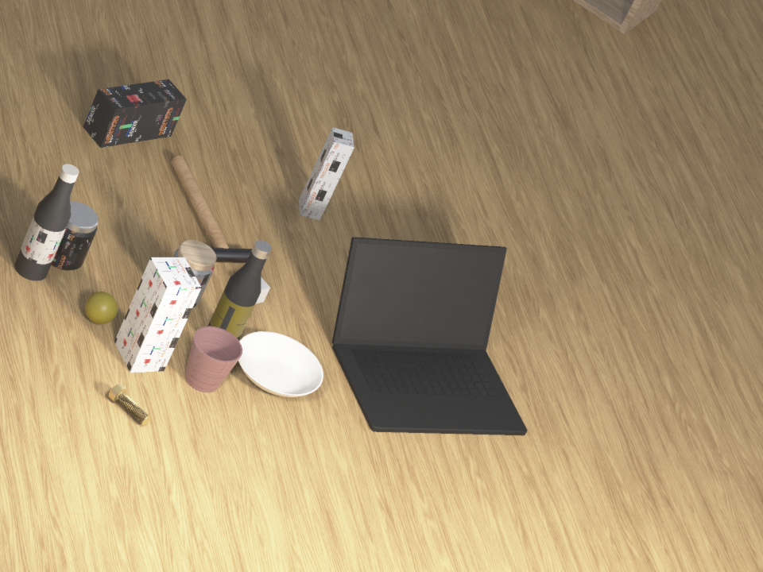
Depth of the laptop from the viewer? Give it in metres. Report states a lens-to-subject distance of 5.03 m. 5.03 m.
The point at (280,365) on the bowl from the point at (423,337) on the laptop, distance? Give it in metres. 0.31 m.
